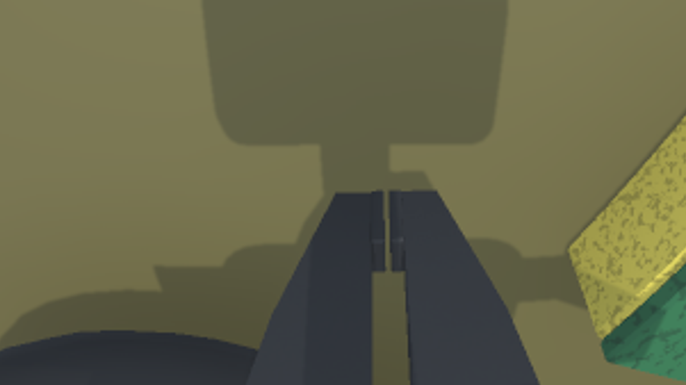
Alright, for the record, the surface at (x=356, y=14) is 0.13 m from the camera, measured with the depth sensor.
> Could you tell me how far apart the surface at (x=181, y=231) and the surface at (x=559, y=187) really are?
0.114 m.
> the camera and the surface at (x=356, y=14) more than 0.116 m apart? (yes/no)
Yes.
